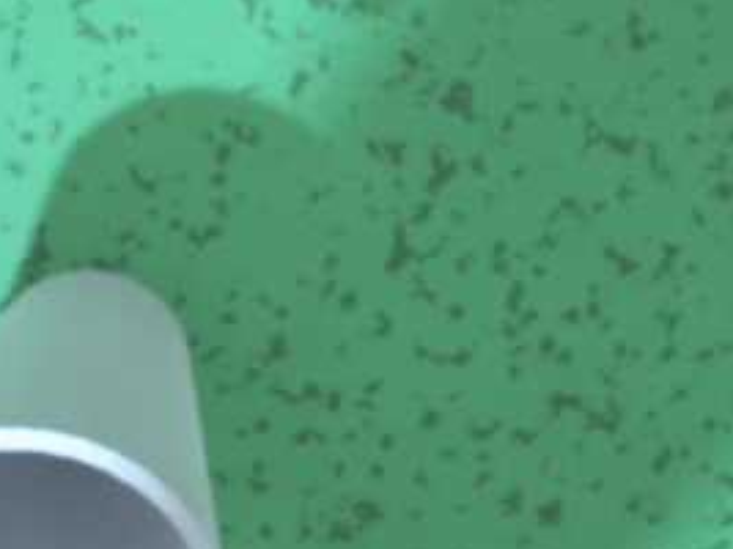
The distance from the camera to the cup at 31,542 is 0.301 m.
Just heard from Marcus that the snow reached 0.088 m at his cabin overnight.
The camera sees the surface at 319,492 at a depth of 0.348 m.
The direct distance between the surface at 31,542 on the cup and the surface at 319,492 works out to 0.074 m.
